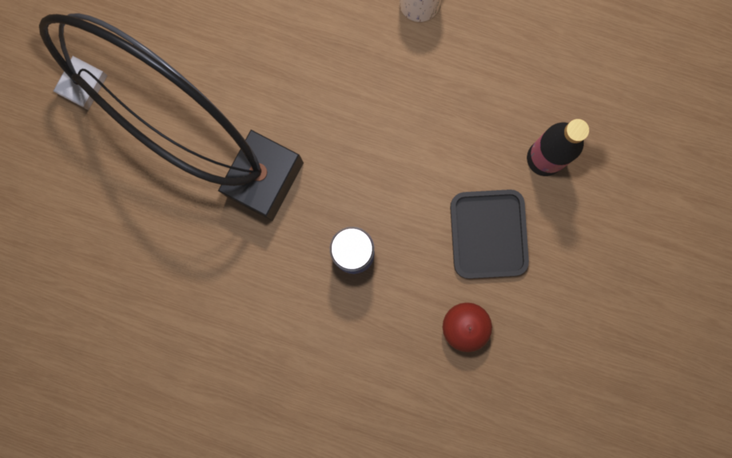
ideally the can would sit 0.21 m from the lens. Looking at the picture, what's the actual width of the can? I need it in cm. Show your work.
Depth ≈ 128.2 cm
Endpoints: (329, 250), (374, 250)
Span in pixels = 374 - 329 = 45 px
Focal length ≈ 870 px
Actual span = depth * span in pixels / focal length = 128.2 * 45 / 870 = 6.6 cm
